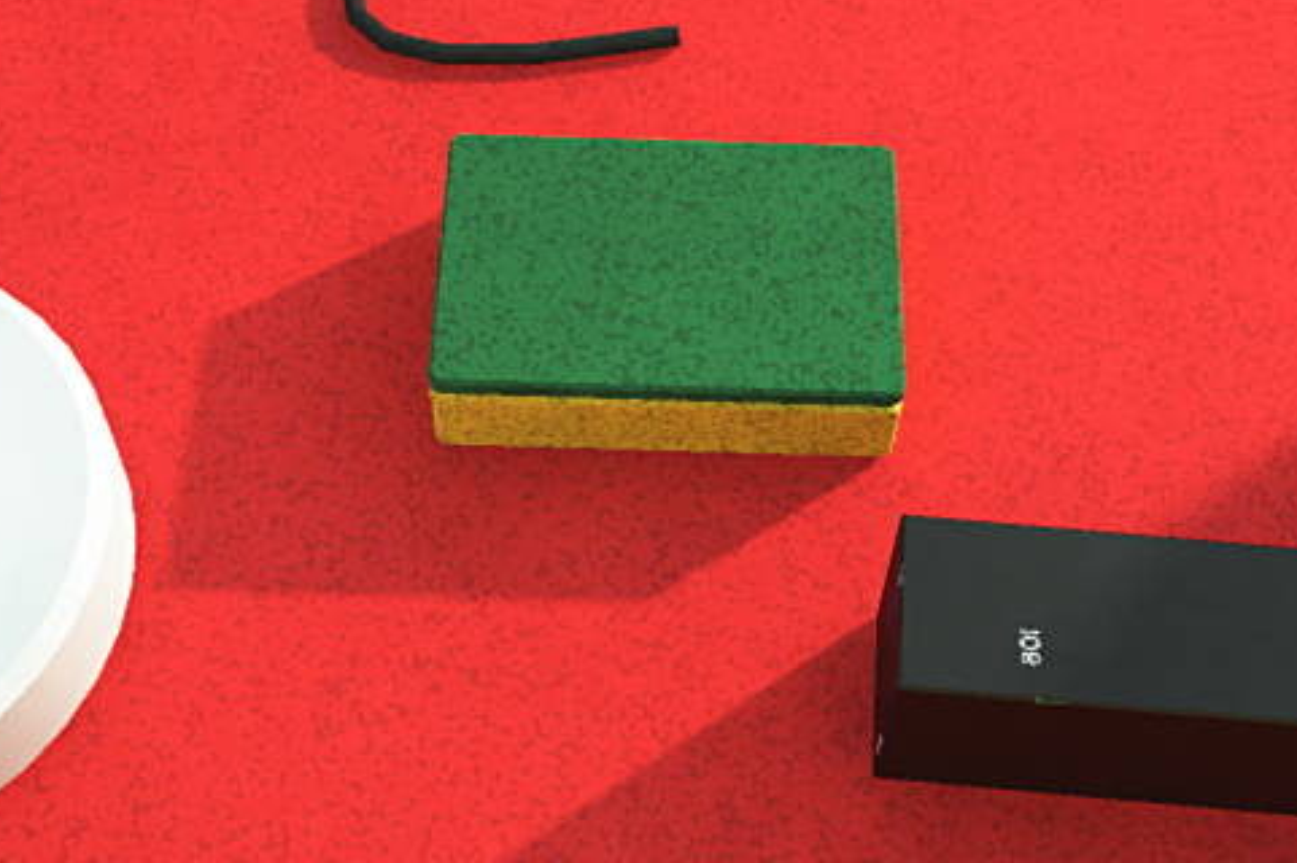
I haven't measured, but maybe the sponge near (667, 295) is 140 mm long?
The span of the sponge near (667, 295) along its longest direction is 106 mm.
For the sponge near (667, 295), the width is 74 mm.
